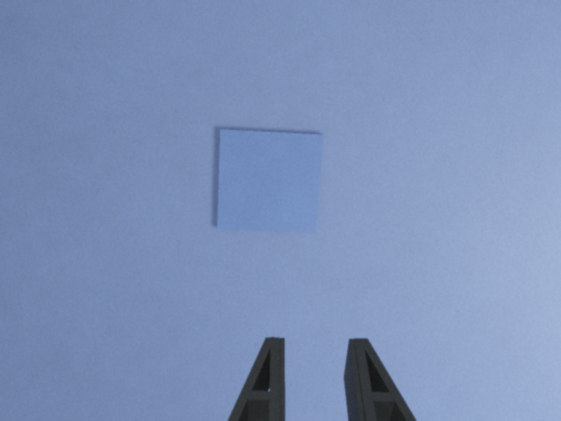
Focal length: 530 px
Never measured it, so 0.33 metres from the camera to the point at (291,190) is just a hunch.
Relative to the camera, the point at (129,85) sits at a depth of 0.286 metres.
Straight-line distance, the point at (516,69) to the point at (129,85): 0.213 metres.
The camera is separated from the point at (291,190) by 0.302 metres.
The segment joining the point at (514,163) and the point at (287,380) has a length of 0.19 metres.
